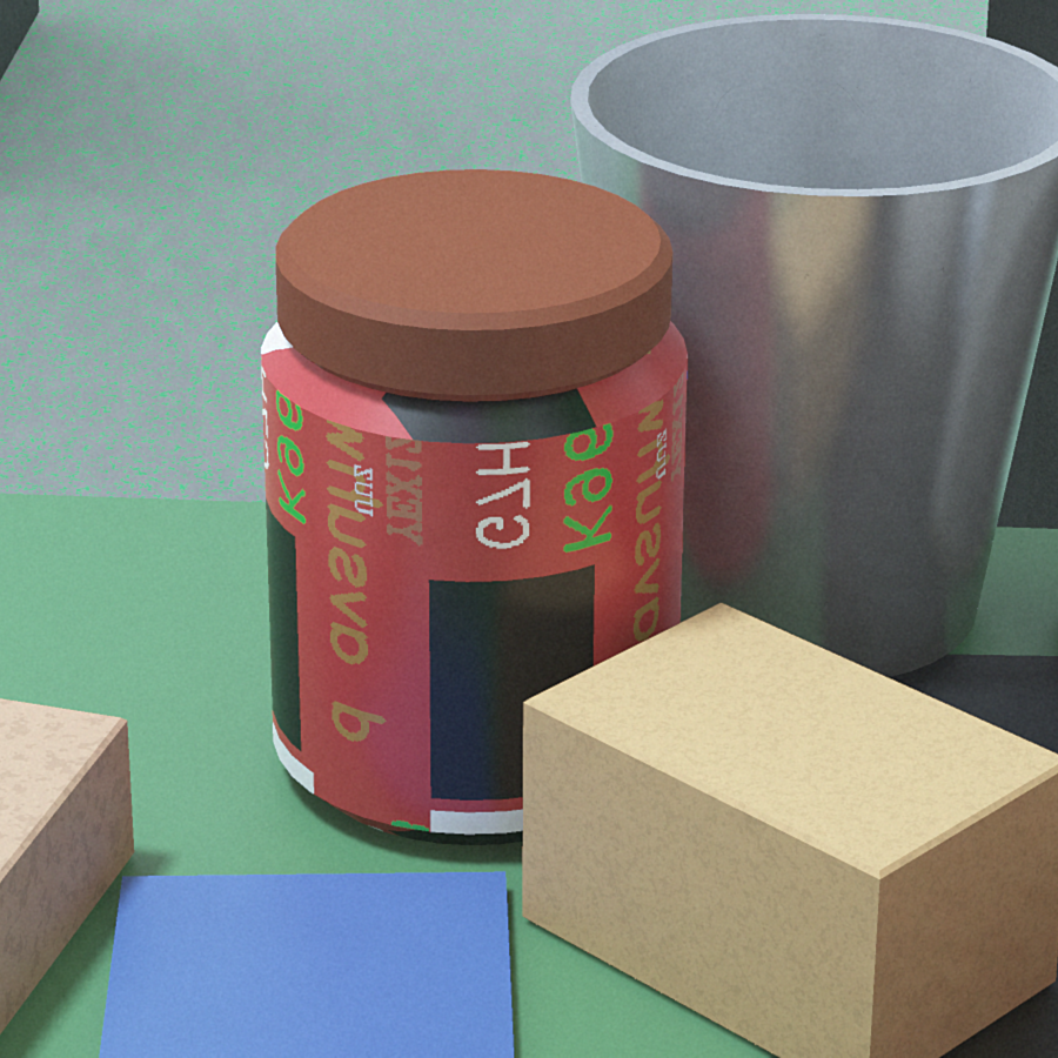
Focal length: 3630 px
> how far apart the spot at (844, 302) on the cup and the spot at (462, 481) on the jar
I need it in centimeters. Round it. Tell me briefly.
It's about 8 centimeters.
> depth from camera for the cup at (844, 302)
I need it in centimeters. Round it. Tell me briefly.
It's roughly 61 centimeters from the lens.
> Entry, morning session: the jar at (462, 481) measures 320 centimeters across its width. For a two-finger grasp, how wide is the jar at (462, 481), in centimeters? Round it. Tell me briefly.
About 7 centimeters, going by the photo. Is 320 centimeters a typo?
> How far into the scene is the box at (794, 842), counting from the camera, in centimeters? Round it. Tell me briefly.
It's 53 centimeters away.
